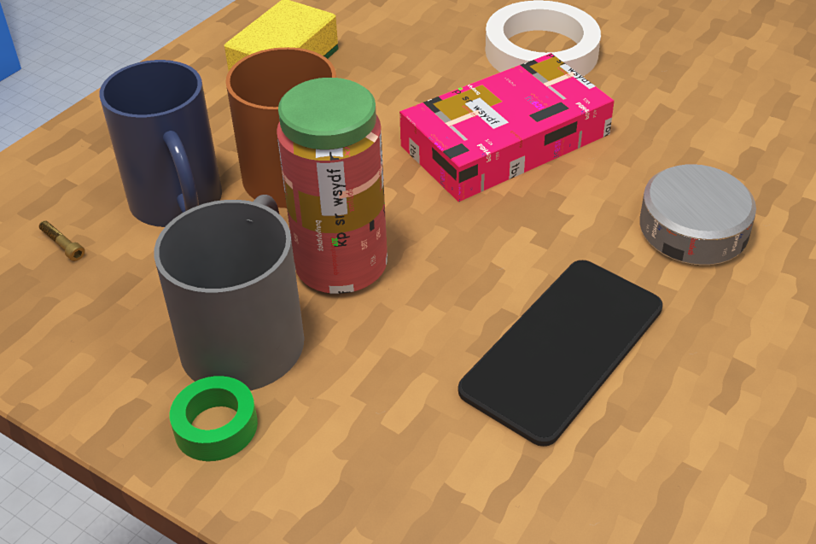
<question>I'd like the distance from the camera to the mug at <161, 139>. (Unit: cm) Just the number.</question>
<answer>74.2</answer>
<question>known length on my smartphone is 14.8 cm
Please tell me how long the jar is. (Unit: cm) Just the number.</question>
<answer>15.5</answer>
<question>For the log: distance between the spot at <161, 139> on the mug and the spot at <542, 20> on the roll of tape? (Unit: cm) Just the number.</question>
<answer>41.5</answer>
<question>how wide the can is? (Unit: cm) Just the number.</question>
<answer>8.3</answer>
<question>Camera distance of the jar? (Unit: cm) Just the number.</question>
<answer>67.5</answer>
